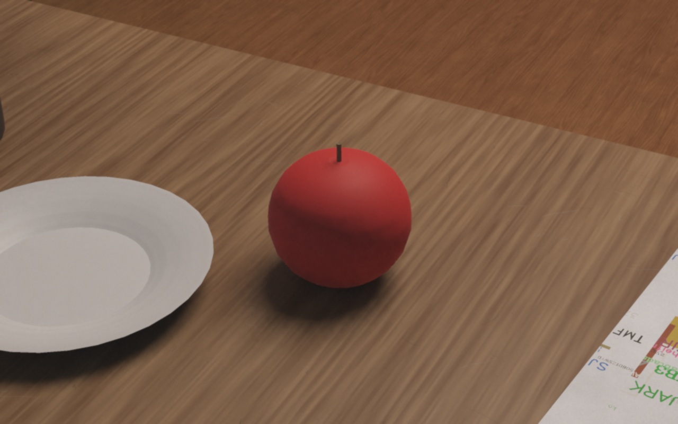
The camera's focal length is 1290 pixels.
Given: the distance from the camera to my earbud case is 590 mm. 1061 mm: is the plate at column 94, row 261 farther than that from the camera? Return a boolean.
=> False
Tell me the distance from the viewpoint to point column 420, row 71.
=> 2534 mm.
